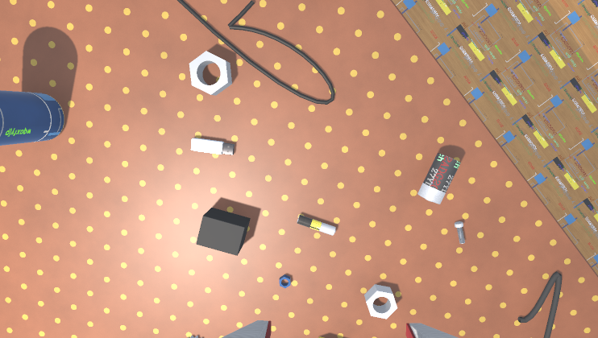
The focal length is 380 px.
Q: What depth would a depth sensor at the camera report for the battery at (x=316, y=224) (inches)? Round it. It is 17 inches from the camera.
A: 17
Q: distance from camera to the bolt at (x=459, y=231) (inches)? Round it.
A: 17
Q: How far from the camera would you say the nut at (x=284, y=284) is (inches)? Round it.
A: 18
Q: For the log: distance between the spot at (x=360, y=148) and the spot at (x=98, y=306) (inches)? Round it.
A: 15
